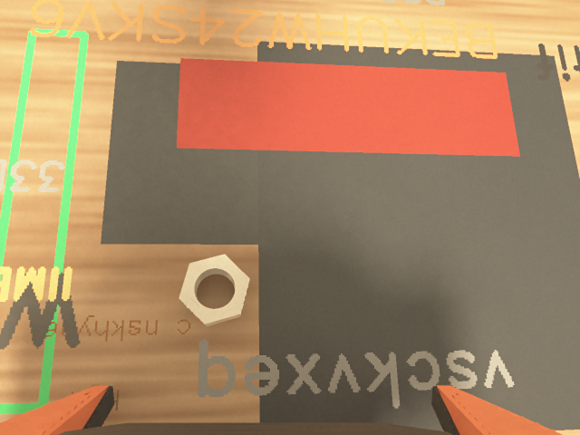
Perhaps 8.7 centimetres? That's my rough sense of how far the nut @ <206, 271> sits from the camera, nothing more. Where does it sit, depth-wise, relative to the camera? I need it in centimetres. about 12.7 centimetres
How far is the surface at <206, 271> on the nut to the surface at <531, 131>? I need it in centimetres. about 11.4 centimetres
